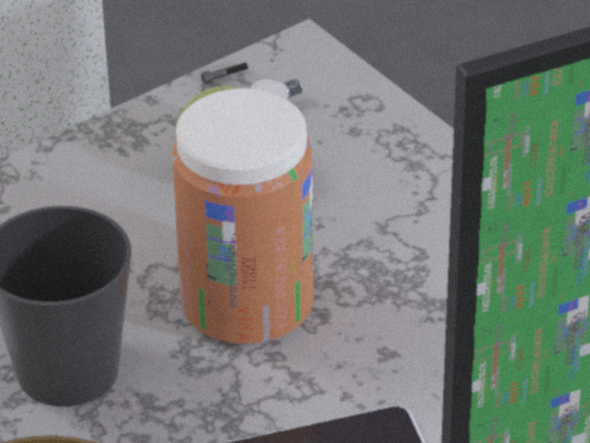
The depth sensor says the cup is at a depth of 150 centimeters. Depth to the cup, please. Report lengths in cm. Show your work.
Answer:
Depth ≈ 150.0 cm (from the question)
No estimate is needed, so the answer is 150.0 cm.
